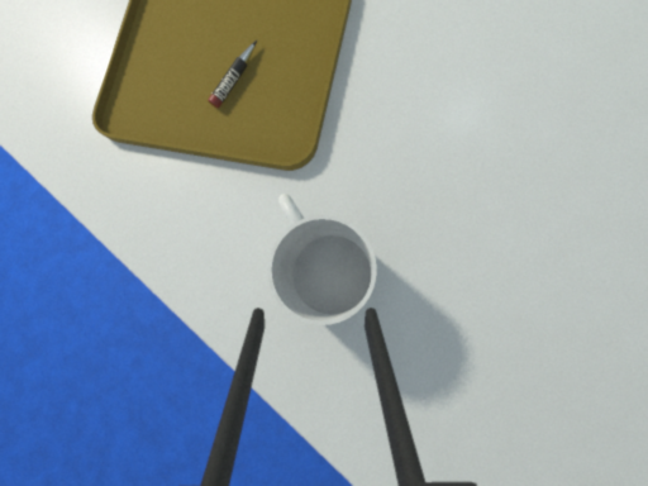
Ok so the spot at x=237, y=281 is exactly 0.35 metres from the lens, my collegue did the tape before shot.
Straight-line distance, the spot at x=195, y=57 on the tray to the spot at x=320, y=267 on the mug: 0.3 metres.
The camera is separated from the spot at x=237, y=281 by 0.35 metres.
